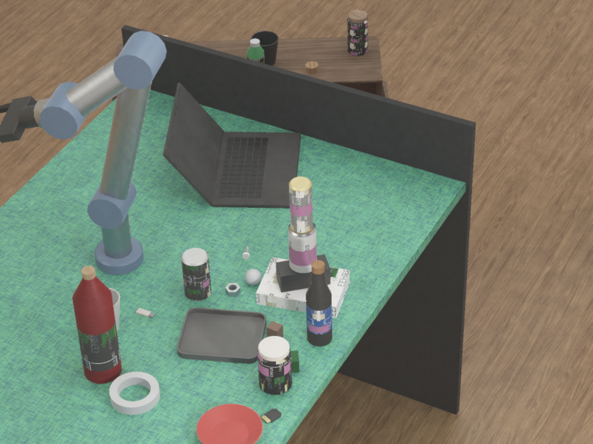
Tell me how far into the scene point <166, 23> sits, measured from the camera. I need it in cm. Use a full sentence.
The distance between the lens and point <166, 23> is 642 cm.
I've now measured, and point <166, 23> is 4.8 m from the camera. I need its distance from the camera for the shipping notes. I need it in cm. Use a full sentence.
The z-distance from the camera to point <166, 23> is 480 cm.
